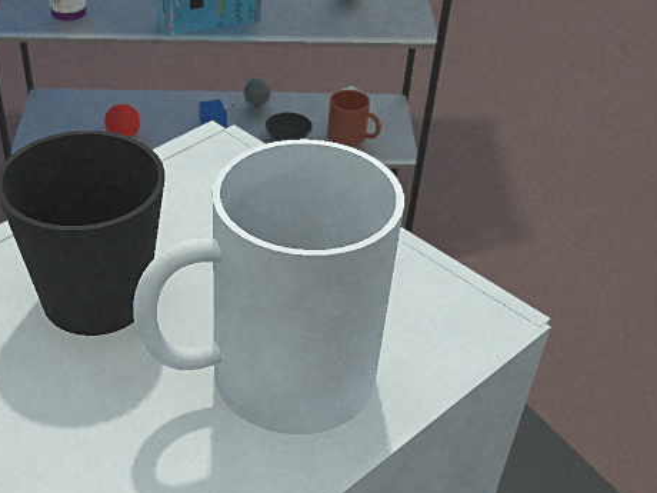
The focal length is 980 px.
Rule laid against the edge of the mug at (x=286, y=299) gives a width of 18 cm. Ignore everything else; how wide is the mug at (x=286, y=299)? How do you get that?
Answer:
Physical size ≈ 18.0 cm (from the question)
No estimate is needed, so the answer is 18.0 cm.
